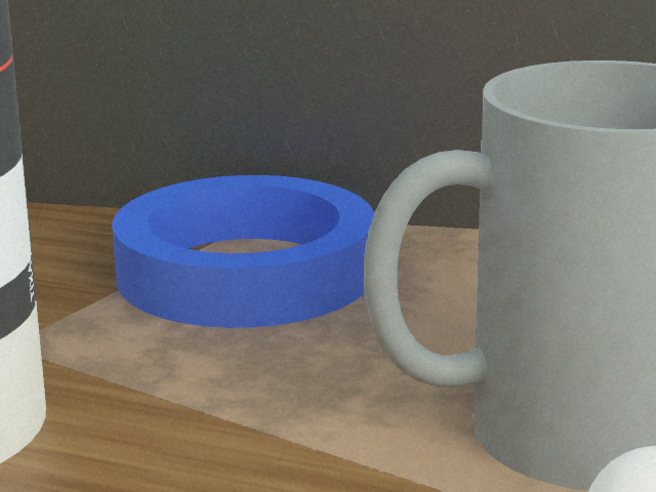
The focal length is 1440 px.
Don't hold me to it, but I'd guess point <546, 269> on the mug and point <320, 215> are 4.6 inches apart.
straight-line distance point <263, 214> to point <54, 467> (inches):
7.8
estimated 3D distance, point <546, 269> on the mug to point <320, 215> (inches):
8
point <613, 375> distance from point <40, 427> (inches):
7.2
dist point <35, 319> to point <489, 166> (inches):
6
